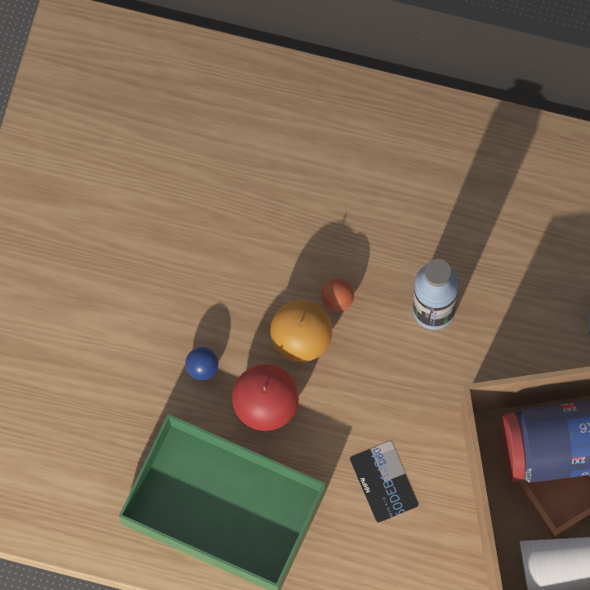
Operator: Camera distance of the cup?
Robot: 3.57 m
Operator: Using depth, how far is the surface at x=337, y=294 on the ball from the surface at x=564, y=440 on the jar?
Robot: 0.34 m
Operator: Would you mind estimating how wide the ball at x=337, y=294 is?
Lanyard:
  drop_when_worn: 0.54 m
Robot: 0.04 m
